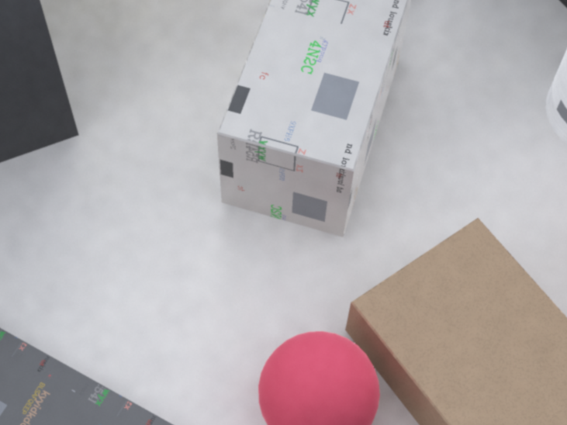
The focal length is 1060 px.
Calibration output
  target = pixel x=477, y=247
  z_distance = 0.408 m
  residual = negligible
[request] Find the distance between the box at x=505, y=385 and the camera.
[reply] 0.383 m
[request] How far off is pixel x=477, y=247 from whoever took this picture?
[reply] 0.408 m
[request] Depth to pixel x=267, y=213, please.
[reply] 0.444 m
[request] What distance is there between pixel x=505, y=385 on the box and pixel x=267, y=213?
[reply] 0.122 m
